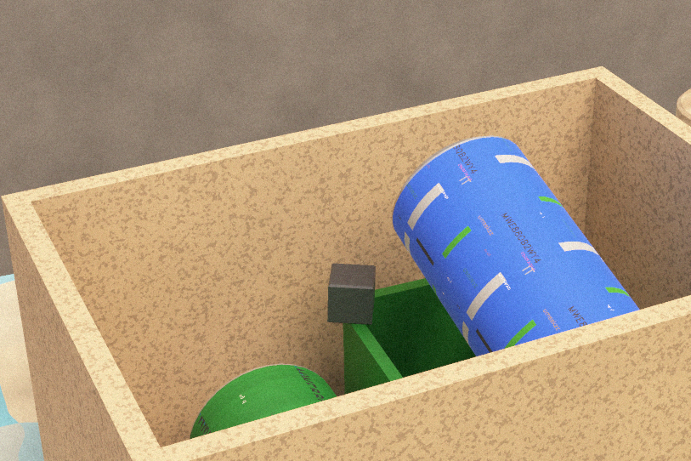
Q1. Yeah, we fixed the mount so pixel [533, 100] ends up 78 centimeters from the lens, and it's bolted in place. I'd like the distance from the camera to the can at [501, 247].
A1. It's 65.4 centimeters away.

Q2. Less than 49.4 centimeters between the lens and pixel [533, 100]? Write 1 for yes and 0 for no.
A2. 0

